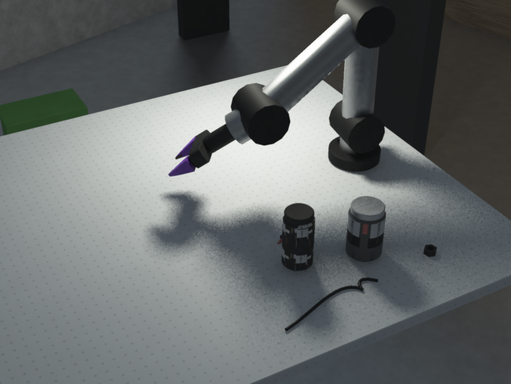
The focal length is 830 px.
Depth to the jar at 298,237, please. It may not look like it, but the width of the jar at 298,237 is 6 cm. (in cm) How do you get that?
Real size ~ 6.0 cm (as stated)
Edge pixels: (282, 236), (314, 237)
Size in the image = sqrt((314 - 282)**2 + (237 - 236)**2) = 32 px
Distance = focal length * real size / size in the image = 830 * 6.0 / 32 = 155.6 cm
